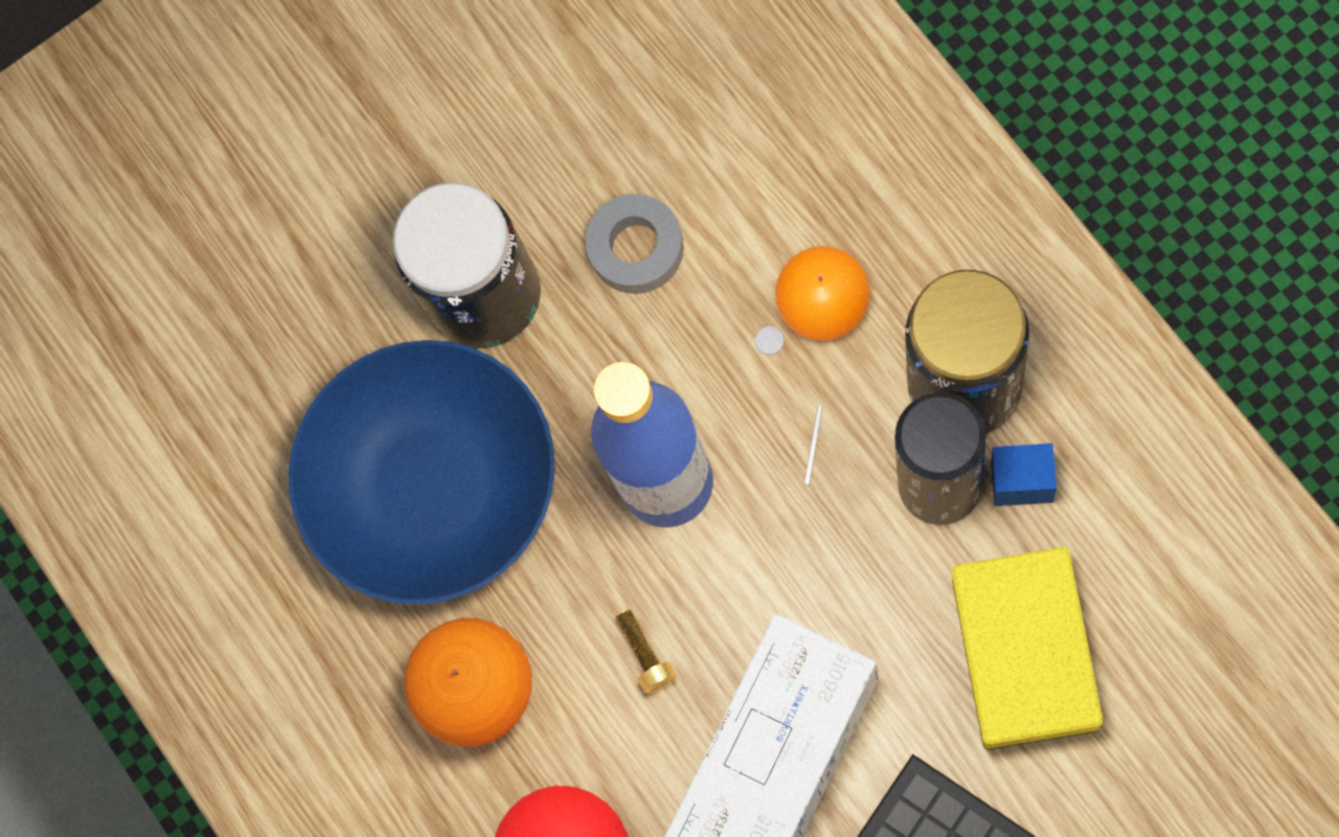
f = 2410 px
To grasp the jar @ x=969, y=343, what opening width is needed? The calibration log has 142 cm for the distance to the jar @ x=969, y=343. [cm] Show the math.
Depth ≈ 142.0 cm (from the question)
Opposite edges: (905, 341), (1027, 357)
Size in pixels = sqrt((1027 - 905)^2 + (357 - 341)^2) = 123 px
Real size = depth * size in pixels / focal length = 142.0 * 123 / 2410 = 7.2 cm
